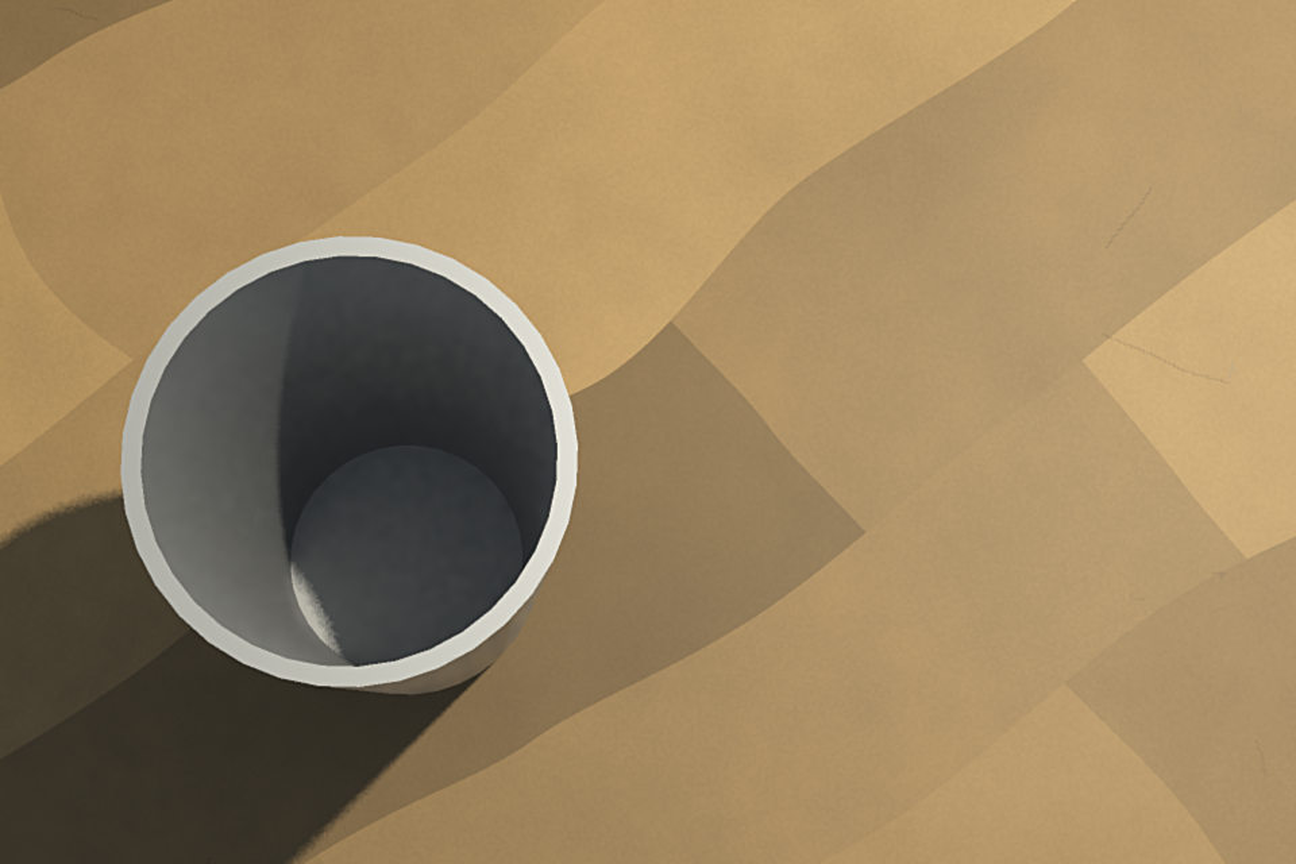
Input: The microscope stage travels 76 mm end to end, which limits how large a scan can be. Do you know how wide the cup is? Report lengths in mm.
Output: 68 mm
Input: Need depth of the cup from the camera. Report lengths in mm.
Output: 622 mm
